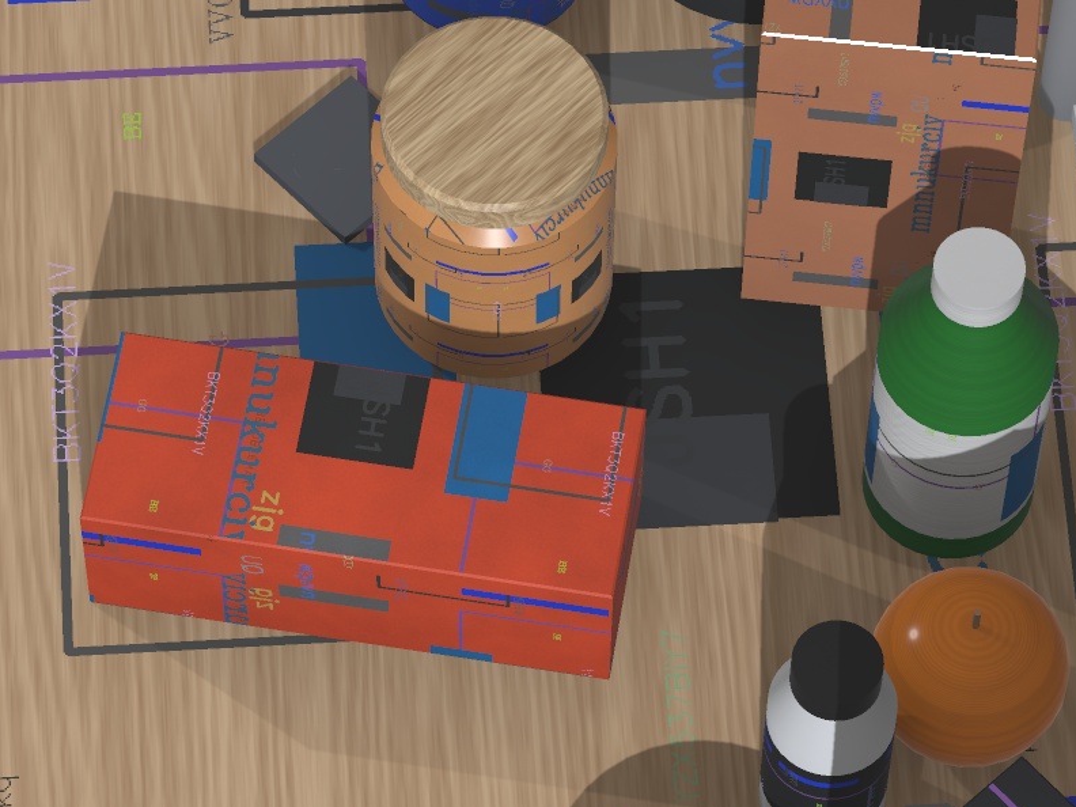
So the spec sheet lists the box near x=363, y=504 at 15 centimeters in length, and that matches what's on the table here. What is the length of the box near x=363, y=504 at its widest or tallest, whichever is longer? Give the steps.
True size = 15.0 cm (given)
So the length is 15.0 cm.
